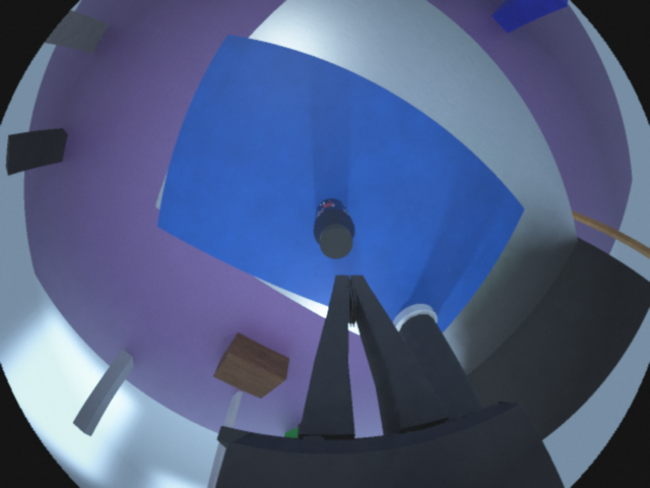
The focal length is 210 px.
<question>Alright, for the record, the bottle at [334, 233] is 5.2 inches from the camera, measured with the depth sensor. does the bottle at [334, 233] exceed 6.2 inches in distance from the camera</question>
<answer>No</answer>
